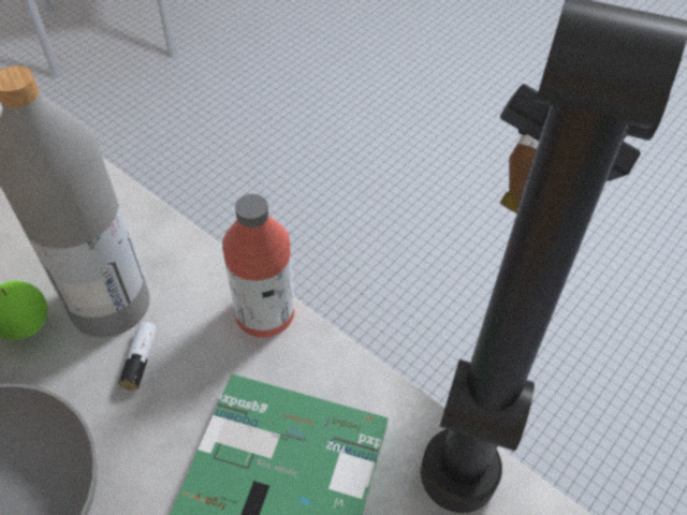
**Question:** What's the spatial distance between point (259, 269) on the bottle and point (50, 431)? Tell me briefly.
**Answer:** 250 millimeters

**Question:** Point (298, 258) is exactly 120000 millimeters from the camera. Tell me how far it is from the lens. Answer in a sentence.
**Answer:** It looks closer to 1935 millimeters, so I'd double-check that 120000 millimeters.

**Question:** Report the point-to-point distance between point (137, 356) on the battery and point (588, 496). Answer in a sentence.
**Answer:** It's about 1180 millimeters.

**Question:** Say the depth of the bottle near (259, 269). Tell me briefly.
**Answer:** Approximately 680 millimeters.

